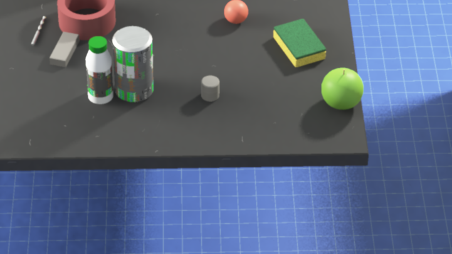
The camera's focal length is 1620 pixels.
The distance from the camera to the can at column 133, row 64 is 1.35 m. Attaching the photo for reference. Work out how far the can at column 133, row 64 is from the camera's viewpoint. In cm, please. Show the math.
Depth: about 135.0 cm (given)
So the depth is 135.0 cm.
